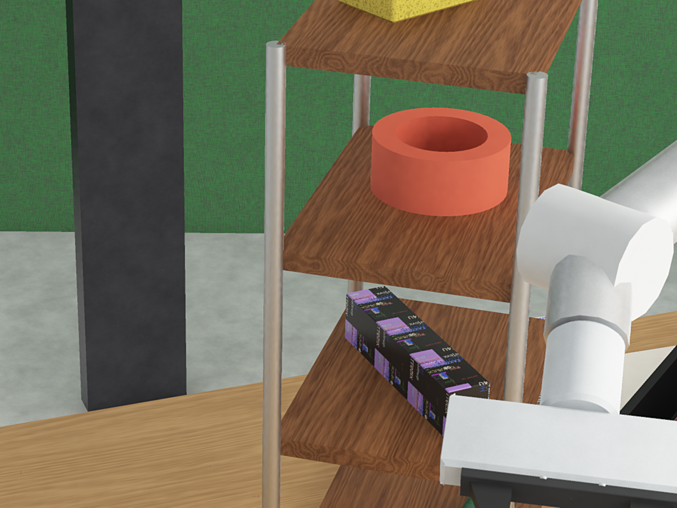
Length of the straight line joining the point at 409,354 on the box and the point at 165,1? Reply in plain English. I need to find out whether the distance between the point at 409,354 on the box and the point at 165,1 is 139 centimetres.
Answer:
Somewhere around 186 centimetres.
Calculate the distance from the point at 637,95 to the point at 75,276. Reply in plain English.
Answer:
Around 130 centimetres, point to point.
